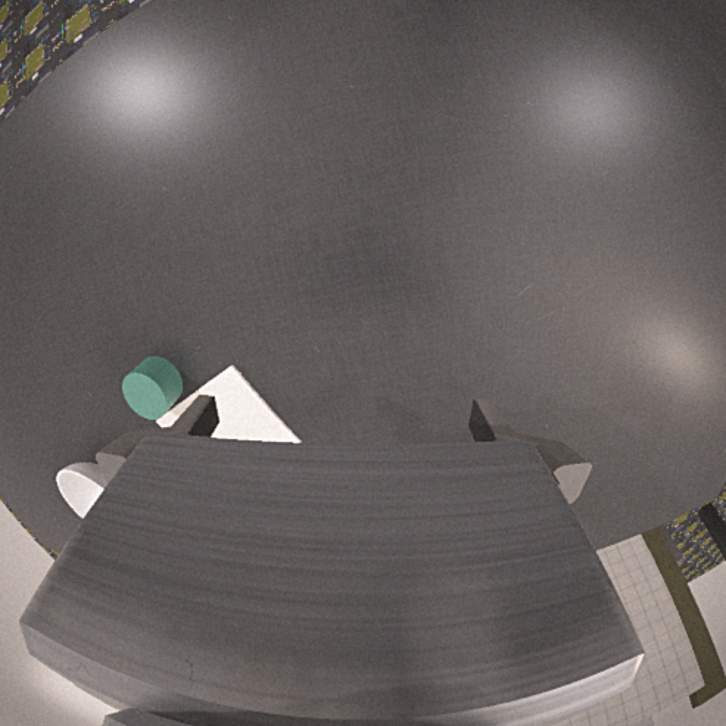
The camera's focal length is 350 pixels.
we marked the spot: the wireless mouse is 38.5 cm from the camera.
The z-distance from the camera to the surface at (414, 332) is 20.6 cm.
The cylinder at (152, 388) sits 20.4 cm from the camera.
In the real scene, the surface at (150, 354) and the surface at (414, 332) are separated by 18.2 cm, point to point.
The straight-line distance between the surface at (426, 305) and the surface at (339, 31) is 16.5 cm.
